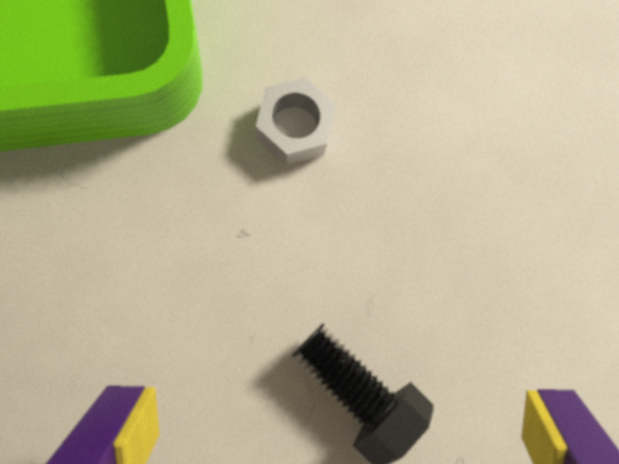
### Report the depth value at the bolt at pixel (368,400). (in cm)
The bolt at pixel (368,400) has a depth from the camera of 16.2 centimeters.

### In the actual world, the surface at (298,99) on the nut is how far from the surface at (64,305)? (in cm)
The 3D distance between the surface at (298,99) on the nut and the surface at (64,305) comes to 8.2 centimeters.

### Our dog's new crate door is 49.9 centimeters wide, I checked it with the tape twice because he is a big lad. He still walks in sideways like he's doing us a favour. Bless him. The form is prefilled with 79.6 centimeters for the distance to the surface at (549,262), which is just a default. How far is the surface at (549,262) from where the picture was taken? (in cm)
The z-distance from the camera to the surface at (549,262) is 18.6 centimeters.

